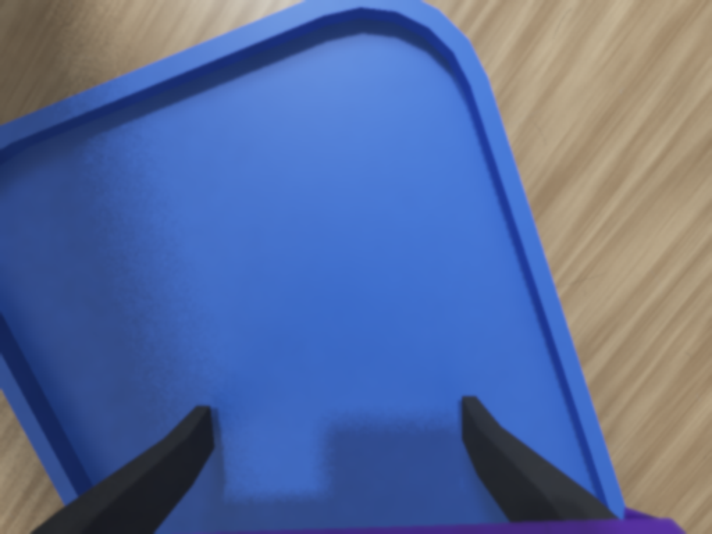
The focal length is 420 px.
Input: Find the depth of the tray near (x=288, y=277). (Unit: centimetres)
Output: 13.3 centimeters
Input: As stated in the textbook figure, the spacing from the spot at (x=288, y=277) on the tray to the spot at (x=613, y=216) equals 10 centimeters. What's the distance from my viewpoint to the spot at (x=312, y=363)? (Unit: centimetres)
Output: 12.9 centimeters
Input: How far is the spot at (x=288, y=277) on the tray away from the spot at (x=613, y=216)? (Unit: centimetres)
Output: 10 centimeters
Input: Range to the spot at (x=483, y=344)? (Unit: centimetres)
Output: 12.9 centimeters
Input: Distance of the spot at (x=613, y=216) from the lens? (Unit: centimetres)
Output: 12.7 centimeters
